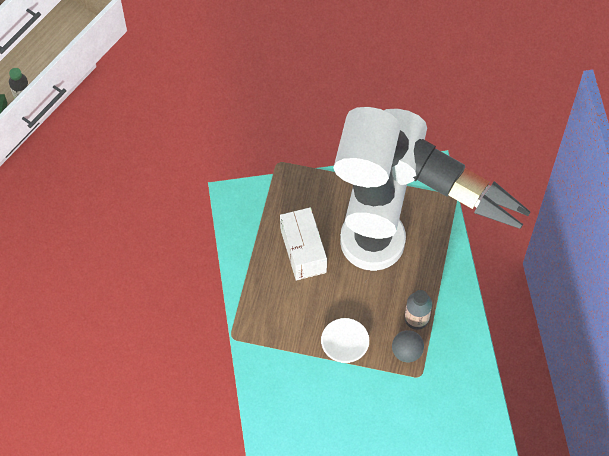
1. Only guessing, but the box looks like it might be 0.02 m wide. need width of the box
0.07 m
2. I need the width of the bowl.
0.1 m
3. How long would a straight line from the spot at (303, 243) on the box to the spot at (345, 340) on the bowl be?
0.22 m
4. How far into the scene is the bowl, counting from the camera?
2.97 m
